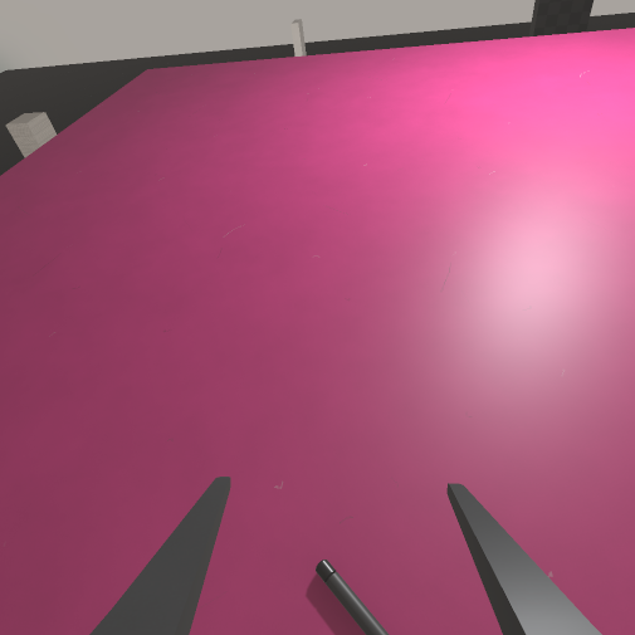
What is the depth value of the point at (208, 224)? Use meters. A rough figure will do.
Relative to the camera, the point at (208, 224) sits at a depth of 0.48 m.
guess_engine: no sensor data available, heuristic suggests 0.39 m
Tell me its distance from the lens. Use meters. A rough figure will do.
The distance between the lens and the point at (208, 224) is 0.48 m.
